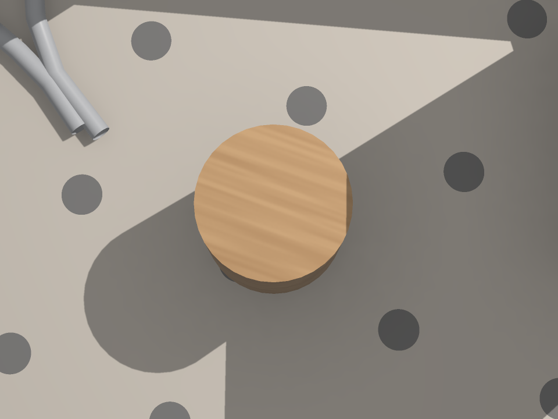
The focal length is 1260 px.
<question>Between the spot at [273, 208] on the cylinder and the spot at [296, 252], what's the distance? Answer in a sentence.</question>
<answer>Going straight from the spot at [273, 208] on the cylinder to the spot at [296, 252] covers 1.4 centimetres.</answer>
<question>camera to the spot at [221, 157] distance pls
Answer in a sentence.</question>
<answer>The depth of the spot at [221, 157] is 36.4 centimetres.</answer>
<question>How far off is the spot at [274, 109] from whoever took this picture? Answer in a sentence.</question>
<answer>The range from the camera to the spot at [274, 109] is 42 centimetres.</answer>
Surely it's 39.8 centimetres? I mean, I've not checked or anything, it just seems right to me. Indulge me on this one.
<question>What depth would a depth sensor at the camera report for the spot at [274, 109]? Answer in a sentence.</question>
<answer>The spot at [274, 109] sits 42 centimetres from the camera.</answer>
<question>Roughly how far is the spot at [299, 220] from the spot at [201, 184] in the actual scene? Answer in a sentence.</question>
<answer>A string stretched from the spot at [299, 220] to the spot at [201, 184] would measure 3 centimetres.</answer>
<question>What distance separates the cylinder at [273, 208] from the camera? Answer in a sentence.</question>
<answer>The cylinder at [273, 208] is at a depth of 36.2 centimetres.</answer>
